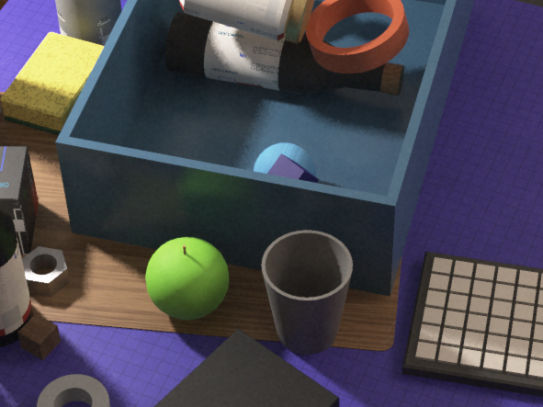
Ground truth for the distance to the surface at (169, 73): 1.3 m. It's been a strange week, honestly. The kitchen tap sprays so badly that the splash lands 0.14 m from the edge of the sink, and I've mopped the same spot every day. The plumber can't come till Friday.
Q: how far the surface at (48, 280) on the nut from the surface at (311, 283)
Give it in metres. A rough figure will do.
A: About 0.2 m.
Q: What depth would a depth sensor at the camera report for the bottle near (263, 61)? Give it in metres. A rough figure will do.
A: About 1.3 m.
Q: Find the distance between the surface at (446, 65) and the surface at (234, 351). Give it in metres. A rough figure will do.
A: About 0.3 m.
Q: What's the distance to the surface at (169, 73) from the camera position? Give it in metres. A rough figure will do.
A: 1.3 m.
